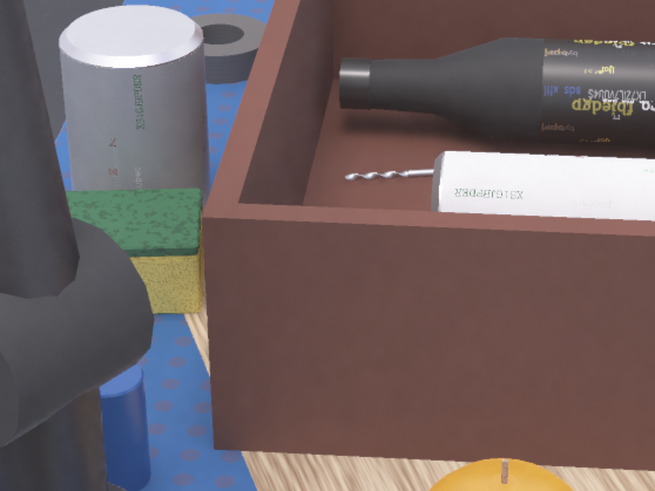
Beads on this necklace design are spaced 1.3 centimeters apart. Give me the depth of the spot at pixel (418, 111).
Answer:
Maybe 113 centimeters.
